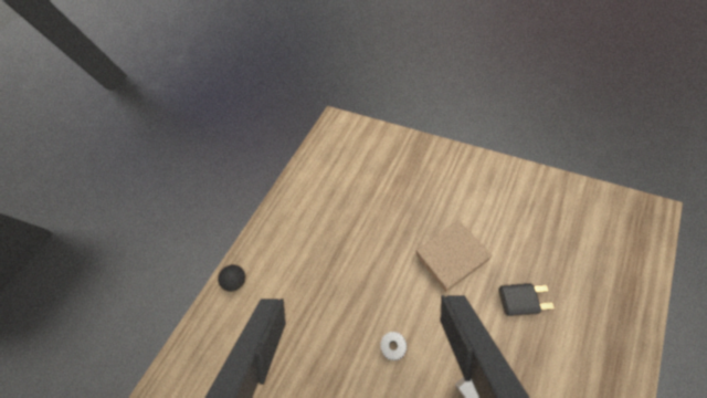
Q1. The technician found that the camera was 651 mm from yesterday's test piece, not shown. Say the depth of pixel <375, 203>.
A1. 524 mm

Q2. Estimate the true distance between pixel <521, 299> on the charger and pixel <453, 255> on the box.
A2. 98 mm

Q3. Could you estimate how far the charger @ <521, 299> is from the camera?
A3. 397 mm

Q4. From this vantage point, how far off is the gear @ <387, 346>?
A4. 402 mm

